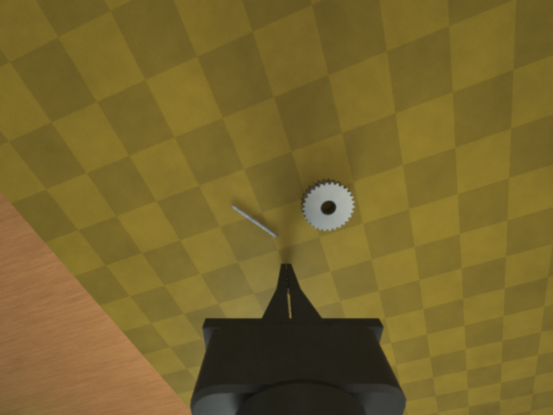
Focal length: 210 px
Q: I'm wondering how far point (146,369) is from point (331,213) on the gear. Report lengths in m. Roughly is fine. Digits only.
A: 1.92
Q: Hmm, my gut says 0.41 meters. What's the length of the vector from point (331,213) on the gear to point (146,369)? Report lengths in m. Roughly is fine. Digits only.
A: 1.92
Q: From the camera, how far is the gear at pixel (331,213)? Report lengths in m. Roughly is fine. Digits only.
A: 0.14
